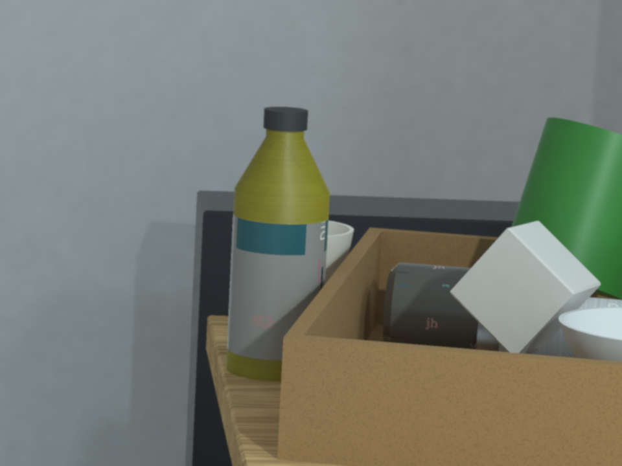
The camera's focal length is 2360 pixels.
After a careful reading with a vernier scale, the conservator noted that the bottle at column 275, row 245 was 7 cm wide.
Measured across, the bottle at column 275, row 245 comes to 7 cm.
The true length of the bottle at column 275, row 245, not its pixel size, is 20 cm.
